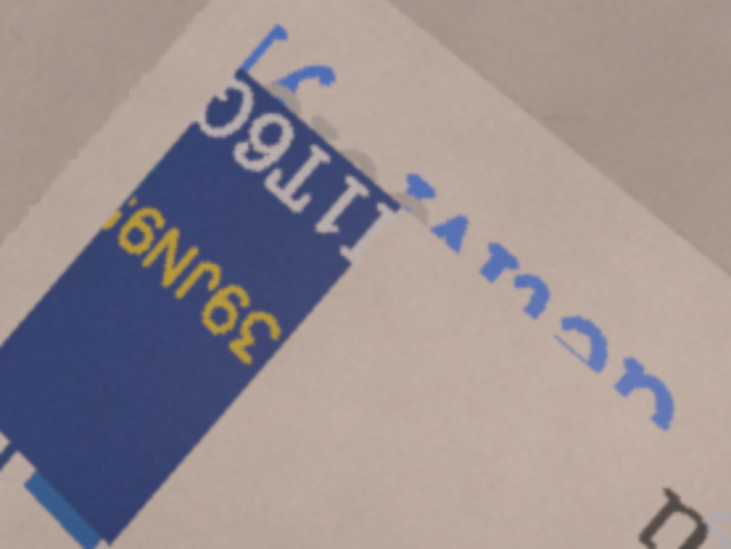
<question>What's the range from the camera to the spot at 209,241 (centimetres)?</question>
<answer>13.5 centimetres.</answer>
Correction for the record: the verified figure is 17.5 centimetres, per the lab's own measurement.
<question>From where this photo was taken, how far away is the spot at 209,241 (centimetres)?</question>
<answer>17.5 centimetres.</answer>
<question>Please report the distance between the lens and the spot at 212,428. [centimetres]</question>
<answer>17.1 centimetres.</answer>
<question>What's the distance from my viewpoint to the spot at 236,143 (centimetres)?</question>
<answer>17.6 centimetres.</answer>
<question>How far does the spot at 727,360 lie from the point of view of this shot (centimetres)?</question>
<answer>15.5 centimetres.</answer>
